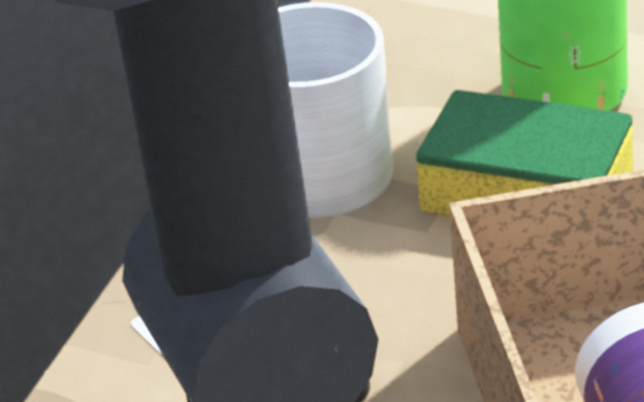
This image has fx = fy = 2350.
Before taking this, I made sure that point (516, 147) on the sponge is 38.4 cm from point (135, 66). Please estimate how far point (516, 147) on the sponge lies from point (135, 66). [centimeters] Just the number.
38.4
